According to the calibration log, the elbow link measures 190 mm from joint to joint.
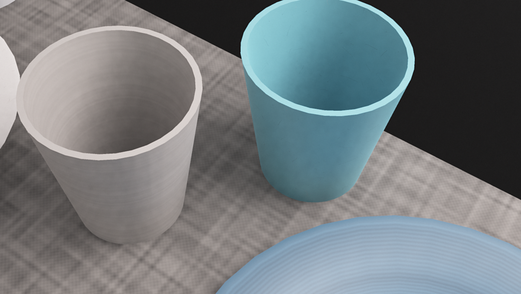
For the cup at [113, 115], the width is 77 mm.
